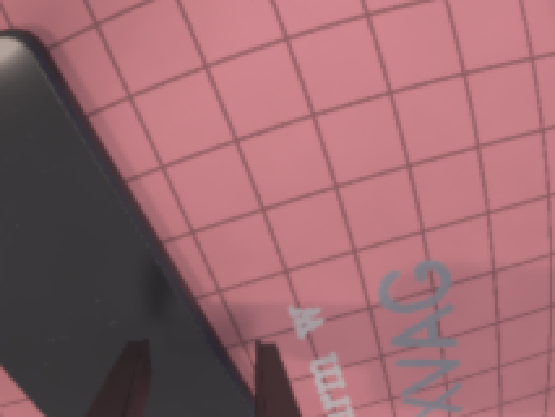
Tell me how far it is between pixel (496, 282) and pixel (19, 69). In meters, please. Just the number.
0.151
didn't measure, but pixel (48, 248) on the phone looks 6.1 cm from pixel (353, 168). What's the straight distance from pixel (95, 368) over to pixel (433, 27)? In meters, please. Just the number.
0.142
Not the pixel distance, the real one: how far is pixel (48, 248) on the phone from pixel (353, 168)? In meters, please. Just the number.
0.087
